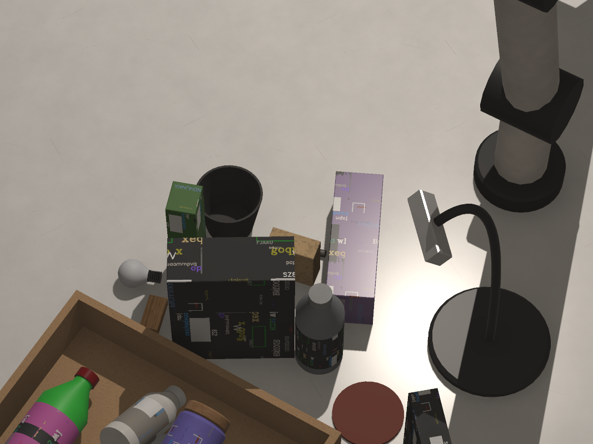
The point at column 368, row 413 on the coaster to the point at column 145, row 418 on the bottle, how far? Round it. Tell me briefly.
approx 1 foot

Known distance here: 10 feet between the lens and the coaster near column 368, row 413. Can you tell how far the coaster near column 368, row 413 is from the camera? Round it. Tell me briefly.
10 feet from the camera.

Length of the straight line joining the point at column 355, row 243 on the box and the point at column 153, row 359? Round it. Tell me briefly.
Straight line: 1 foot.

